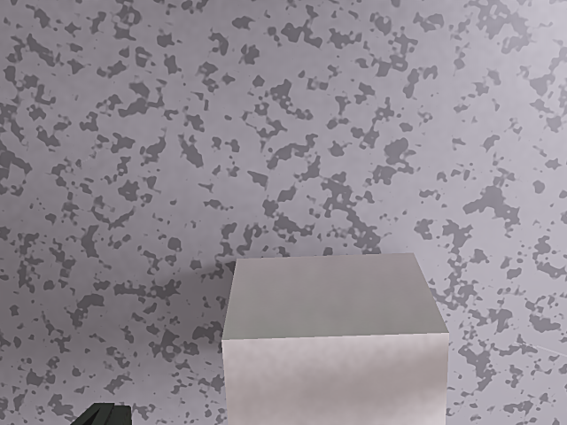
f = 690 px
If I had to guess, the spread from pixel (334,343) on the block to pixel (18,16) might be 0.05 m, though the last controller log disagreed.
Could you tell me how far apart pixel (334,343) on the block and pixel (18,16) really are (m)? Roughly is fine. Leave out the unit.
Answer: 0.1
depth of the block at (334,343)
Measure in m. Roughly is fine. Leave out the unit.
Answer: 0.13
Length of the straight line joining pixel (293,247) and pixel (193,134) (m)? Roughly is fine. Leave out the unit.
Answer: 0.04
